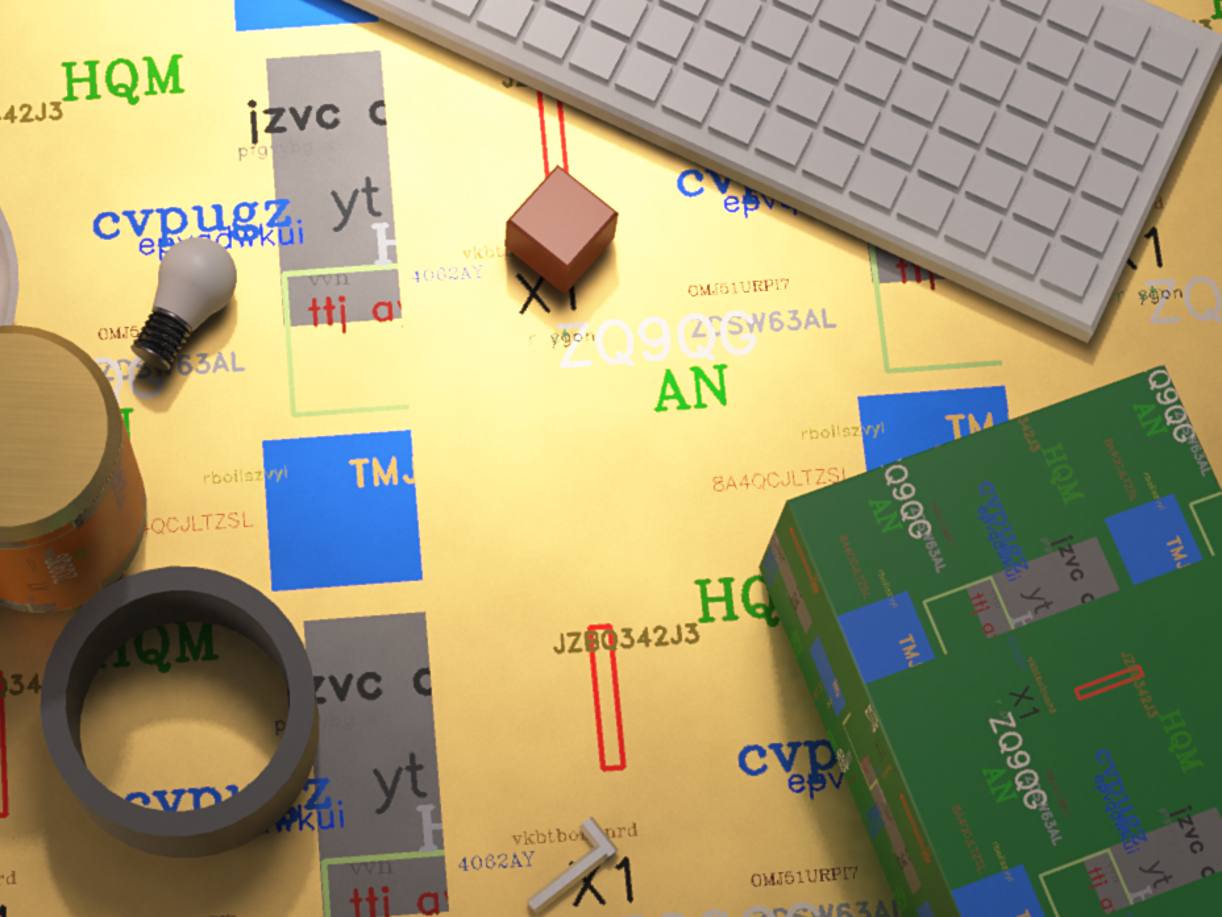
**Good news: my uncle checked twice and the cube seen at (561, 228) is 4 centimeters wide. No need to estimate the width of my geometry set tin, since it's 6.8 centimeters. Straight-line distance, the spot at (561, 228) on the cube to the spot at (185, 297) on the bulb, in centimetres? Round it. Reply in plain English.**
I get 17 centimeters.

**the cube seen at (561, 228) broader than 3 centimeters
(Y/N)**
Y.

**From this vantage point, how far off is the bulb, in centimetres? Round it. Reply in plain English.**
The camera is 139 centimeters from the bulb.

